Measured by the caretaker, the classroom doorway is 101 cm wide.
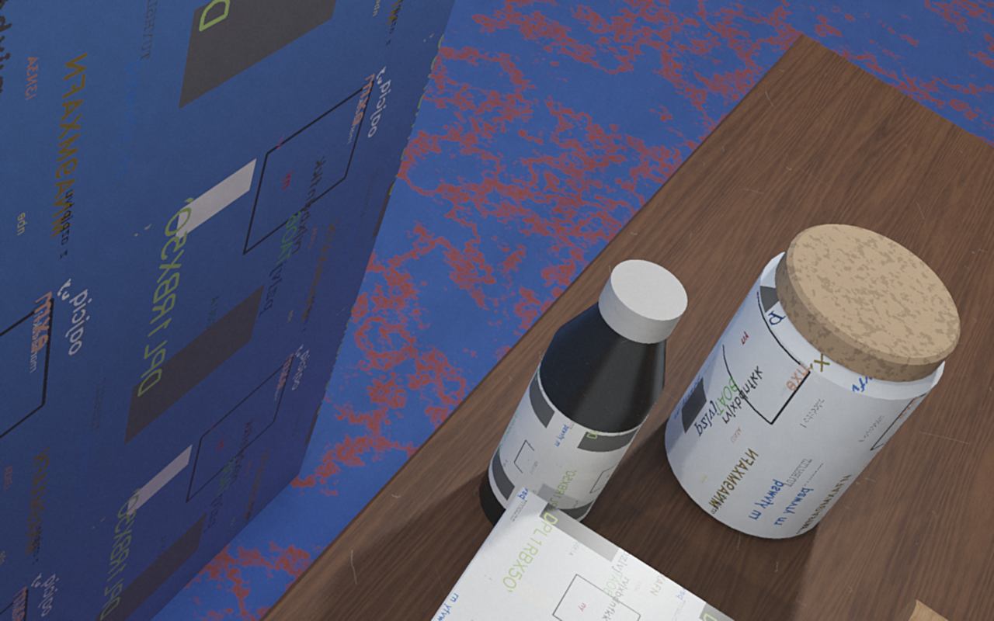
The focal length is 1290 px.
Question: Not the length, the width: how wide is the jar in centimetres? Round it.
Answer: About 8 cm.

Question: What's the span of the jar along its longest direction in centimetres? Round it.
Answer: About 15 cm.

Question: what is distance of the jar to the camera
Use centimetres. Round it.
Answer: About 52 cm.

